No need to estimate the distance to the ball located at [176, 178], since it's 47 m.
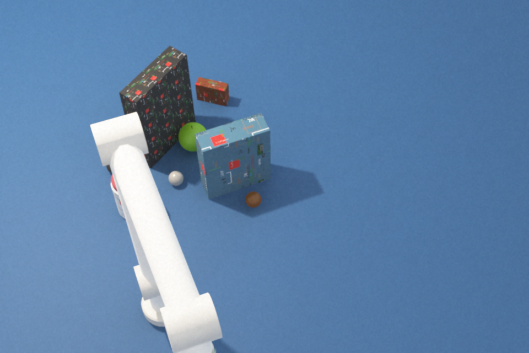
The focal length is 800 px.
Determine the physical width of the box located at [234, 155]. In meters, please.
0.19 m

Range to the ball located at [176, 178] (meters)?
About 2.14 m, going by the photo. Is 47 m a typo?

